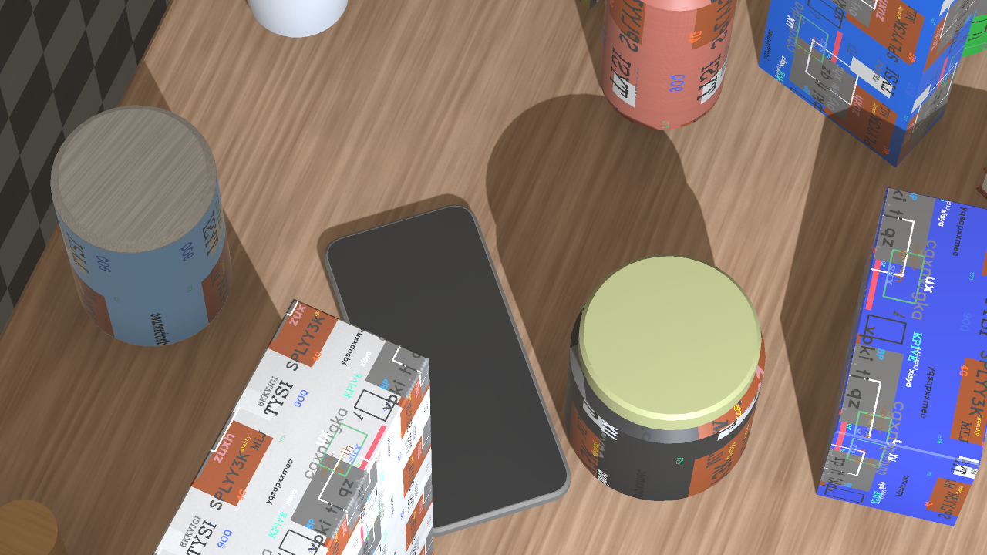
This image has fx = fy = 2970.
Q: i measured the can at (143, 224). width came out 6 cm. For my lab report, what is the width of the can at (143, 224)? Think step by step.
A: Real size ≈ 6.0 cm (your figure)
No estimate is needed, so the answer is 6.0 cm.
